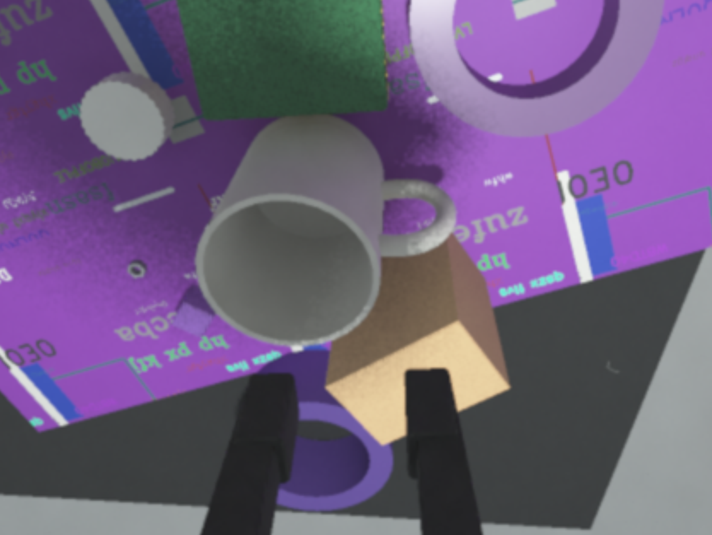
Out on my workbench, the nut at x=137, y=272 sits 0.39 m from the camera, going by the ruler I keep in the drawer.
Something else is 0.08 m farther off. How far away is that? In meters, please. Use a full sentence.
Going by the figure you gave, it's 0.47 m.
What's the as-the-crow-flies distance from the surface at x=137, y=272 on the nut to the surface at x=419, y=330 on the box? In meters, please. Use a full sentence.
From the surface at x=137, y=272 on the nut to the surface at x=419, y=330 on the box it is 0.2 m.
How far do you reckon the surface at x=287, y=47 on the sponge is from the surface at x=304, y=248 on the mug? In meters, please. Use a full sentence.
The straight-line distance between the surface at x=287, y=47 on the sponge and the surface at x=304, y=248 on the mug is 0.12 m.
